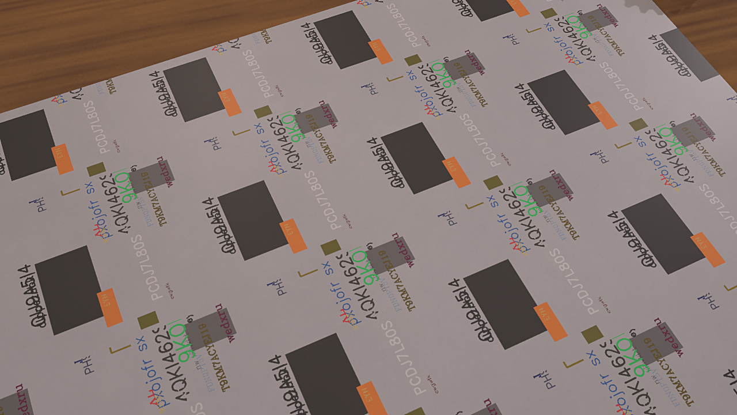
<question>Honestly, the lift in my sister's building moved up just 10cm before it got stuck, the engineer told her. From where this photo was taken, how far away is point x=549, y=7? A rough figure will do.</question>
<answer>26cm</answer>
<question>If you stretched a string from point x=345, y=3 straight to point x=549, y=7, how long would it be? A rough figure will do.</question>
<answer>7cm</answer>
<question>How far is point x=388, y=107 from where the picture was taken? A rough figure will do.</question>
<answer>24cm</answer>
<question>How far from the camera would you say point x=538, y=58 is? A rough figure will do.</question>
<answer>25cm</answer>
